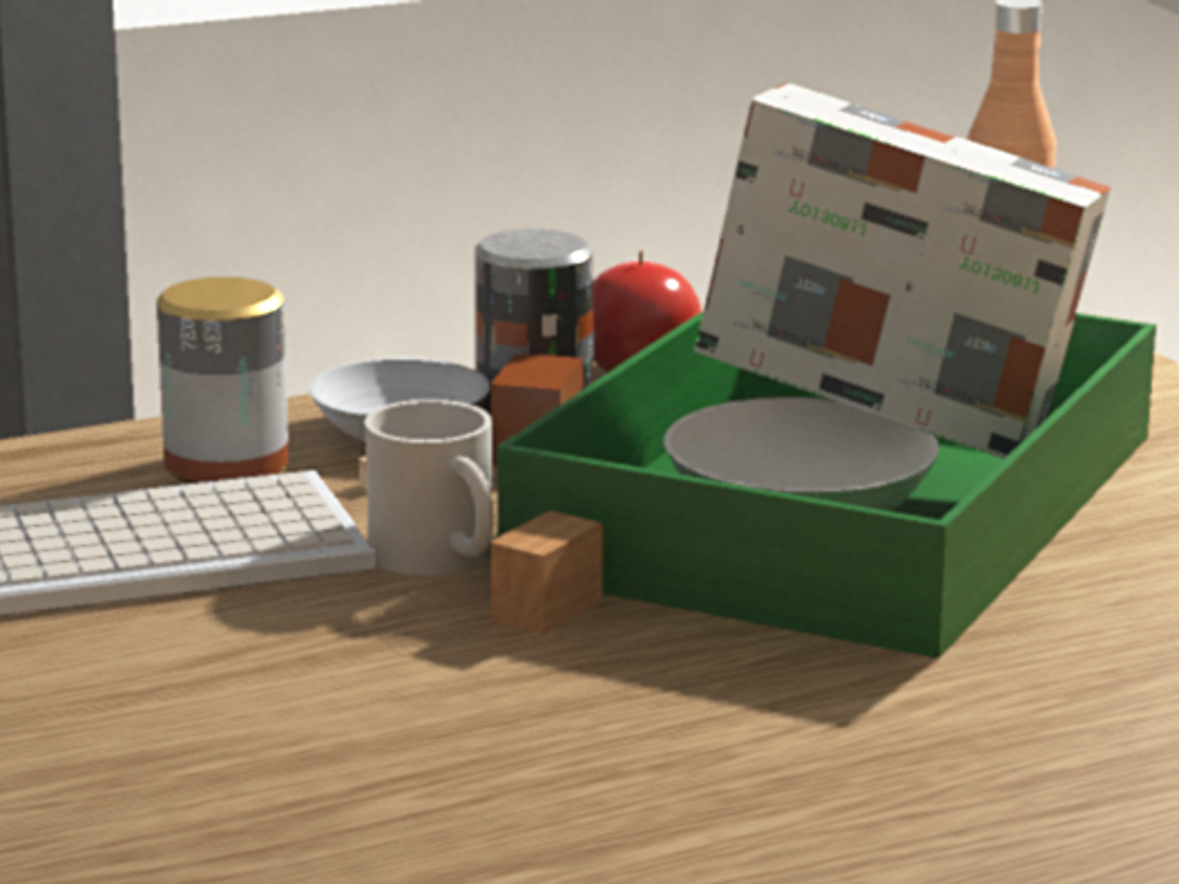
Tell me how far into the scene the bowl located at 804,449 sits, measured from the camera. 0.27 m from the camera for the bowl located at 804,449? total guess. approx. 1.86 m
